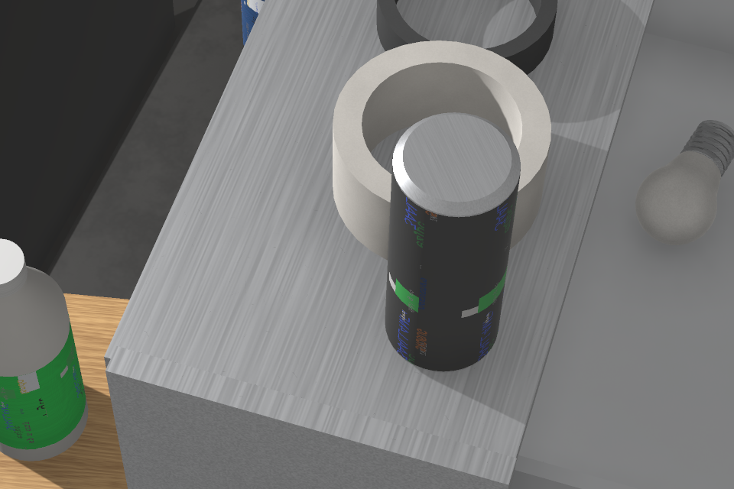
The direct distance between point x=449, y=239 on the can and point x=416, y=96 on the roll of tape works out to 6.7 inches.
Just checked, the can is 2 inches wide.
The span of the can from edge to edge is 2 inches.
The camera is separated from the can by 30.8 inches.
